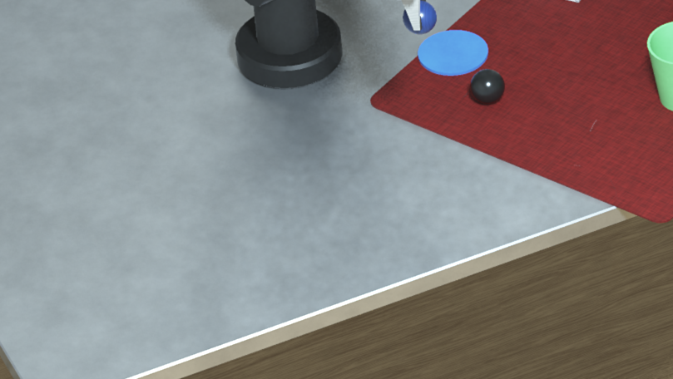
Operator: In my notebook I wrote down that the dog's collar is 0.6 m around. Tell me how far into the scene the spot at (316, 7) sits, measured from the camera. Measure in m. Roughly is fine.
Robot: ~5.1 m.
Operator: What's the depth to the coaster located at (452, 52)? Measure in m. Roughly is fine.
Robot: ~5 m.
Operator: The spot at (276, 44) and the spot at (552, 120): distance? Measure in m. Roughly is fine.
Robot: ~0.4 m.
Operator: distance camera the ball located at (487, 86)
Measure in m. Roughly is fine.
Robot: ~4.9 m.
